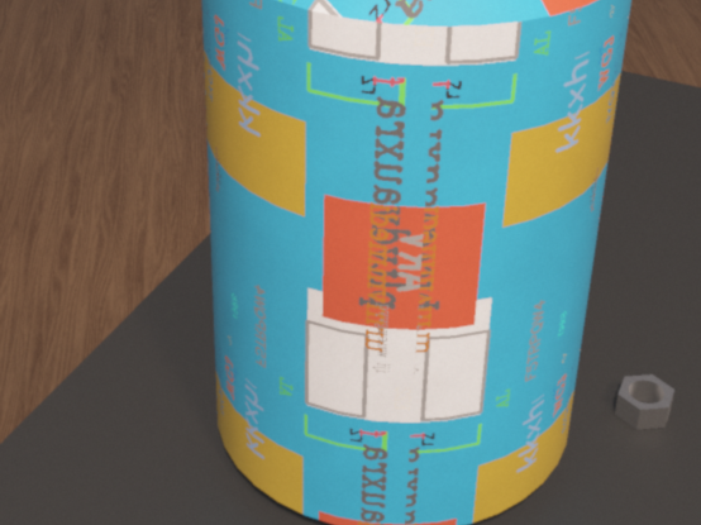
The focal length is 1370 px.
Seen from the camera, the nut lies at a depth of 34.9cm.
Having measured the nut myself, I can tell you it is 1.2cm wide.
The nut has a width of 1.2cm.
